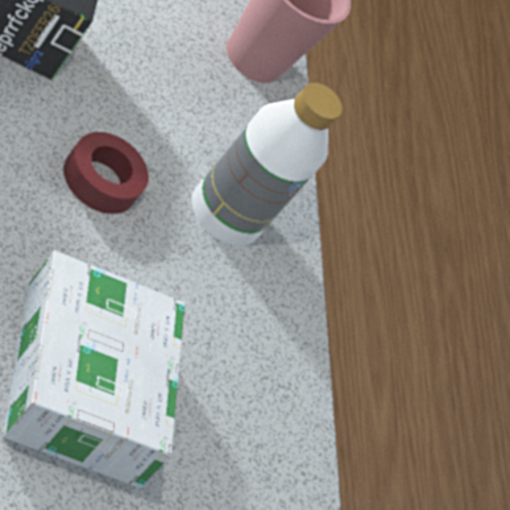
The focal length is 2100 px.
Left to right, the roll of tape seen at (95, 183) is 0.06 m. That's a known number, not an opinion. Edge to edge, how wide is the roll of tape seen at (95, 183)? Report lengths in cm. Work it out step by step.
Real size ≈ 6.0 cm (given)
No estimate is needed, so the answer is 6.0 cm.
